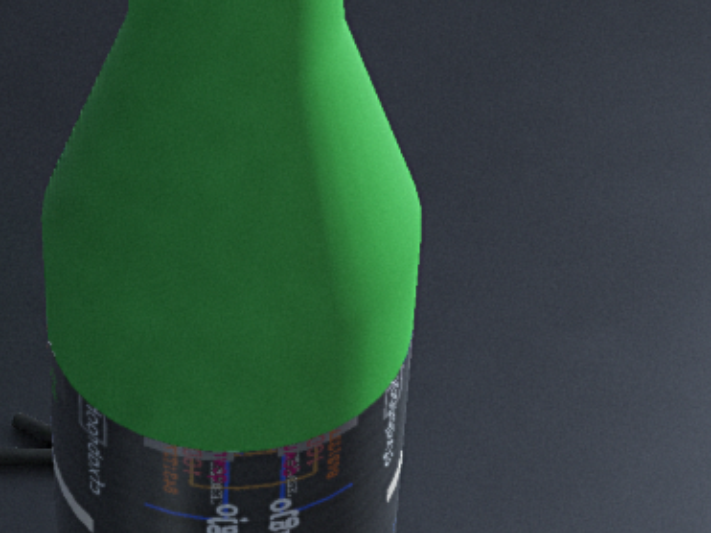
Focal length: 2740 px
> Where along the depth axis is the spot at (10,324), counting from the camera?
Maybe 0.603 m.
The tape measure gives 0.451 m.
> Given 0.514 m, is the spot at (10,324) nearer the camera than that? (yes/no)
yes
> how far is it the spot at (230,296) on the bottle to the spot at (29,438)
It comes to 0.136 m.
